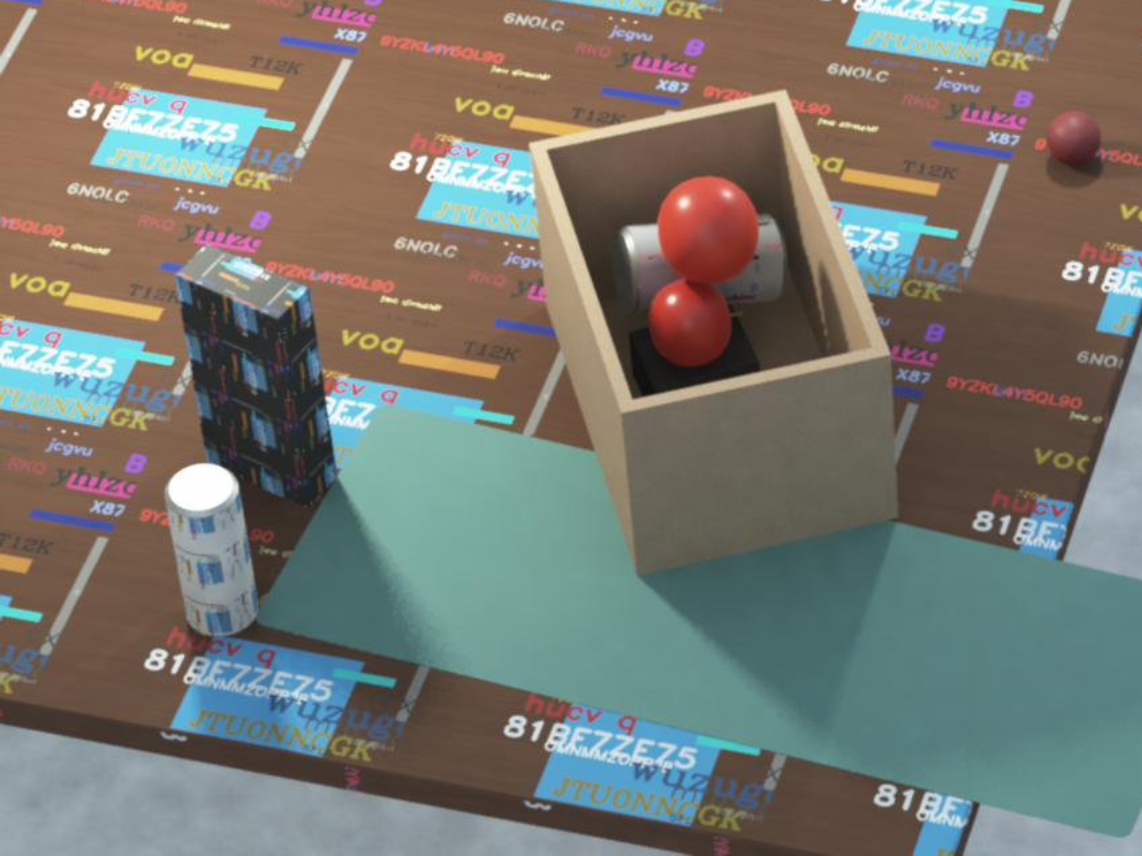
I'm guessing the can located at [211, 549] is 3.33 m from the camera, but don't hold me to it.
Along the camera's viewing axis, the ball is 4.27 m out.
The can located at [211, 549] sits 3.91 m from the camera.
